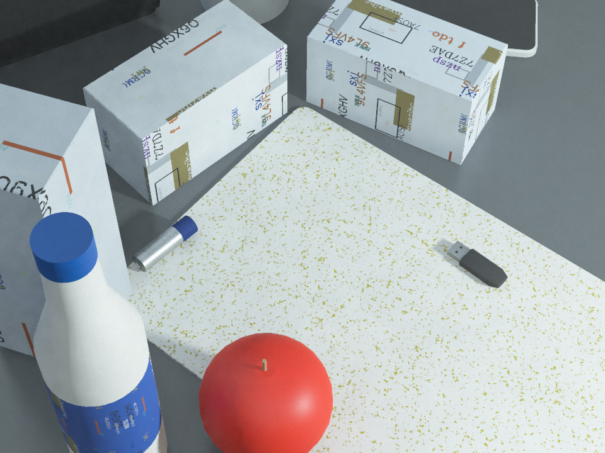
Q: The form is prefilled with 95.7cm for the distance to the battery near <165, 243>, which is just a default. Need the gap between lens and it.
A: 81.4cm or so.
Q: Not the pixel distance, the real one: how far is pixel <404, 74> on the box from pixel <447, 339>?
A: Close to 19.3cm.
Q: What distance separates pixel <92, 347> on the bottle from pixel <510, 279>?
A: I get 33.5cm.
